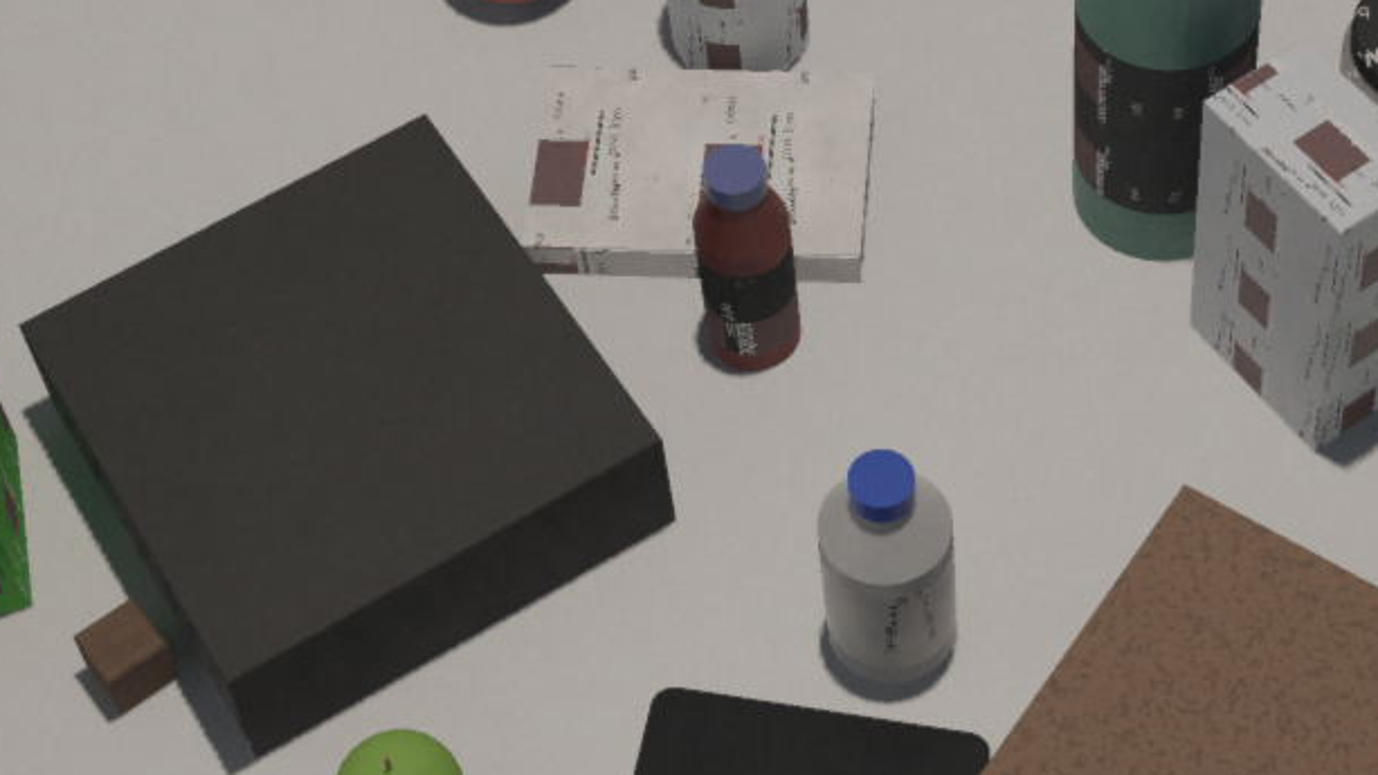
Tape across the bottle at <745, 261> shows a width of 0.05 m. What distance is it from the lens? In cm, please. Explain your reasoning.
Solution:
Real size = 5.0 cm (given)
Opposite edges: (699, 262), (792, 252)
Size in the image = √((792 − 699)² + (262 − 252)²) = 94 px
Focal length ≈ 3210 px
Distance = focal length × real size / size in the image = 3210 × 5.0 / 94 = 170.7 cm
